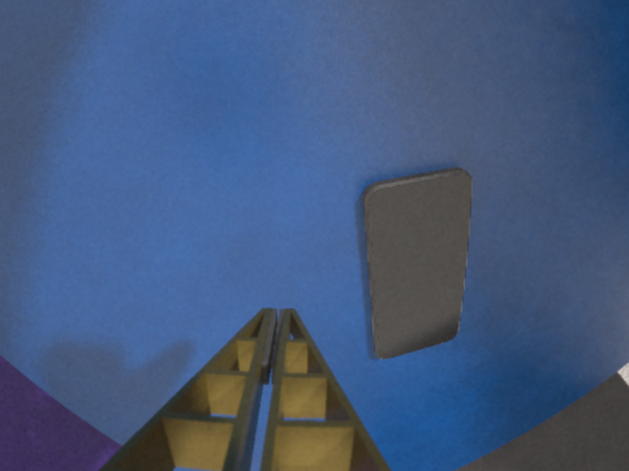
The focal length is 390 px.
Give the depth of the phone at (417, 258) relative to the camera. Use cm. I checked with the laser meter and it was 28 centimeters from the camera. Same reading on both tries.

28

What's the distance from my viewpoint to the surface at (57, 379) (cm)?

28.7

